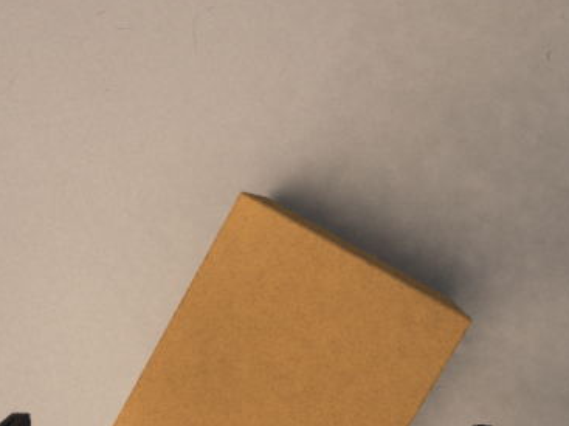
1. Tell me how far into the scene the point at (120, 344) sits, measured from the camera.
It's 268 mm away.
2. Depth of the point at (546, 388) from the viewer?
Maybe 248 mm.
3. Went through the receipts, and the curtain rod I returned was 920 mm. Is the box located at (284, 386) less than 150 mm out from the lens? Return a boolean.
false
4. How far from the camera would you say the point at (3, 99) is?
Looks like 277 mm.
